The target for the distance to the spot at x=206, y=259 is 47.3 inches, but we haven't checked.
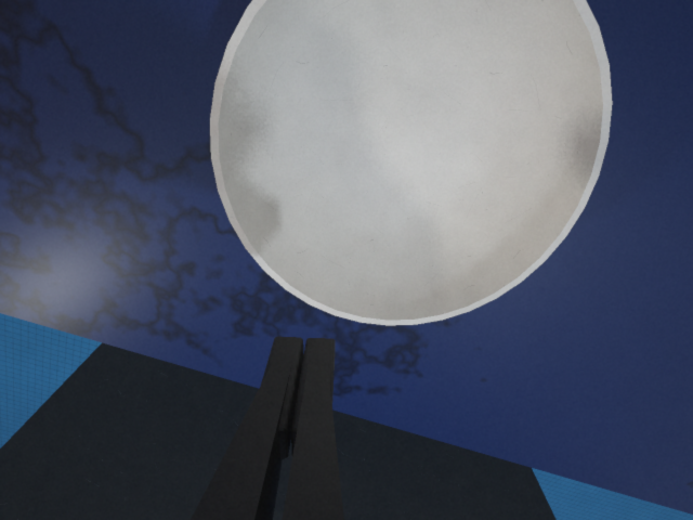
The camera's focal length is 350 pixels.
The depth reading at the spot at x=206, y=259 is 7.9 inches.
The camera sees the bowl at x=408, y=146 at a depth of 6.6 inches.
